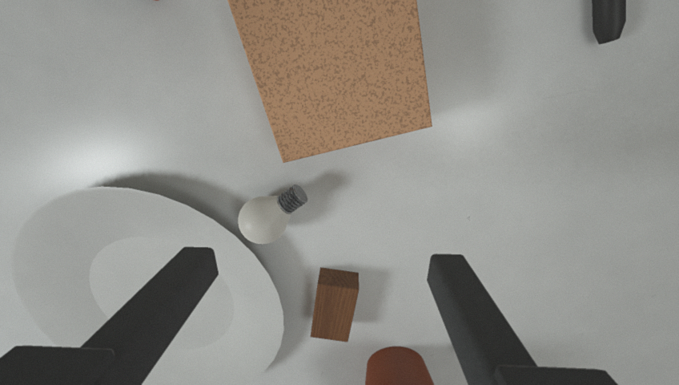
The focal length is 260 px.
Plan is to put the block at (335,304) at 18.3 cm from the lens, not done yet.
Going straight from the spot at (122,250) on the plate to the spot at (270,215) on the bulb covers 13.3 cm.
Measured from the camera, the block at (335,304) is 19 cm away.
